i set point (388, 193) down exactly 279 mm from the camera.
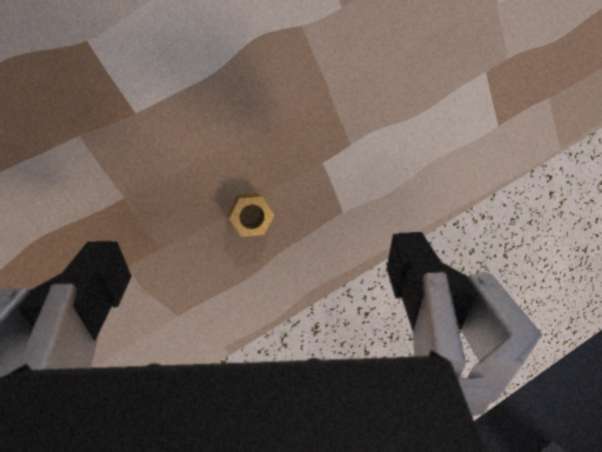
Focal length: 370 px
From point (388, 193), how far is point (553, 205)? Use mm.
~168 mm
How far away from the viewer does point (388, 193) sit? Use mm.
279 mm
